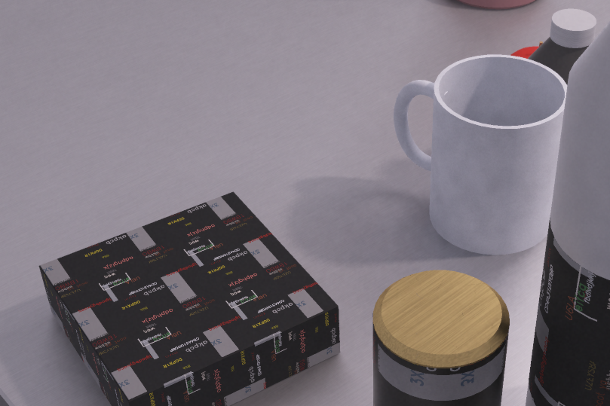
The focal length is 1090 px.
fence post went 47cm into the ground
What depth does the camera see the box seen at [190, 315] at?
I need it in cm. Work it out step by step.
Real size: about 13.7 cm
Opposite edges: (82, 360), (294, 259)
Size in pixels = sqrt((294 - 82)^2 + (360 - 259)^2) = 235 px
Depth = focal length * real size / size in pixels = 1090 * 13.7 / 235 = 63.5 cm
